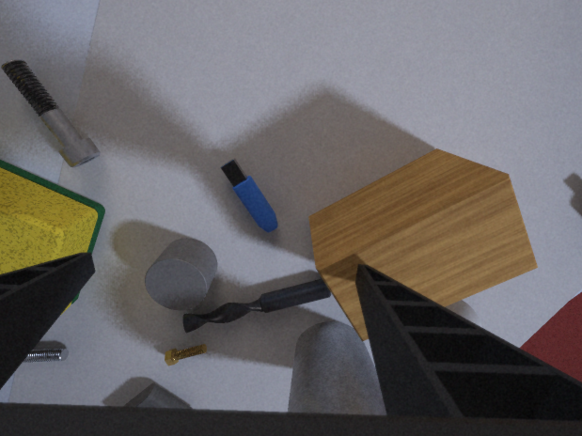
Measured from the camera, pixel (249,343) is 20.7 cm away.
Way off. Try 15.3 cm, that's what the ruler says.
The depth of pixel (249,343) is 15.3 cm.
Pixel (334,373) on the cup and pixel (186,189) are 9.4 cm apart.
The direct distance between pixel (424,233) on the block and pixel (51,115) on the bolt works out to 12.8 cm.
